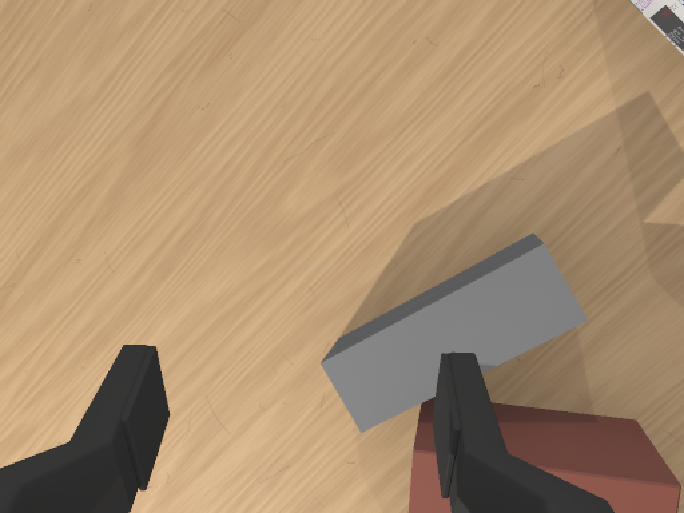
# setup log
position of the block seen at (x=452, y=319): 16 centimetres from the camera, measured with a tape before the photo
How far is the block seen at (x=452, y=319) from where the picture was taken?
16 centimetres from the camera.
